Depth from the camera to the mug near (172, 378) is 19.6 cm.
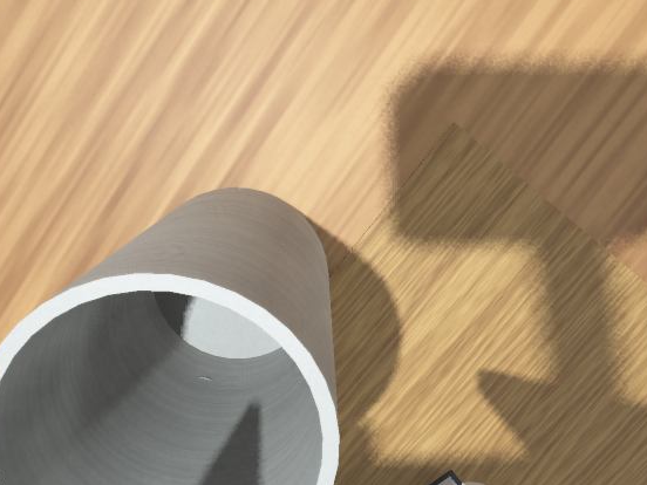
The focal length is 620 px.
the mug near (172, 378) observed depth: 19.6 cm
